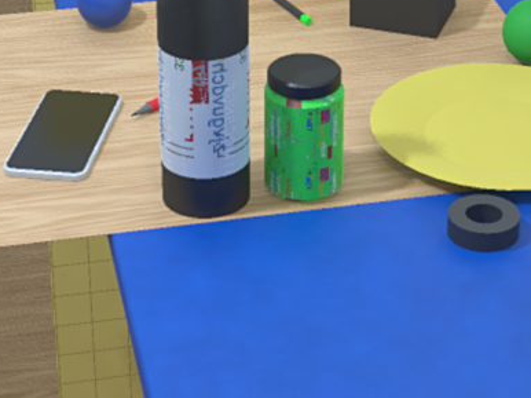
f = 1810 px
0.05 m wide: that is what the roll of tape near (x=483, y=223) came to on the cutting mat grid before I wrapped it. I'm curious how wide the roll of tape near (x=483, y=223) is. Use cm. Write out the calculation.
True span ≈ 5.0 cm (as stated)
So the width is 5.0 cm.
